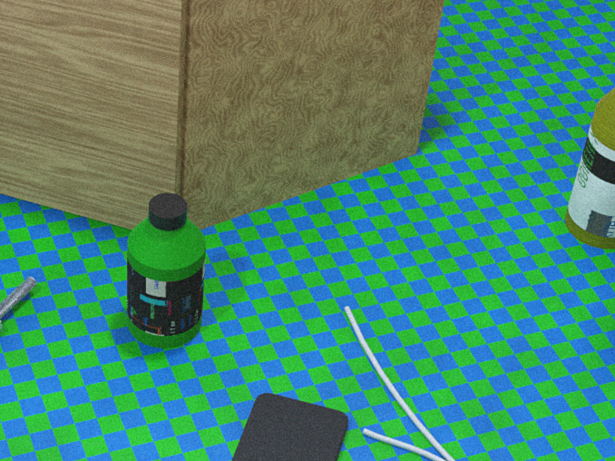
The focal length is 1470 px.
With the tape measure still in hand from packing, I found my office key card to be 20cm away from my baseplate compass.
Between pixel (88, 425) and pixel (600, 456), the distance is 40.6cm.
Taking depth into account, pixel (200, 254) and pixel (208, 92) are 14.3cm apart.
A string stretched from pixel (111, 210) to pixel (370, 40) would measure 27.3cm.
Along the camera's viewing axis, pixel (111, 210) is 130.1cm out.
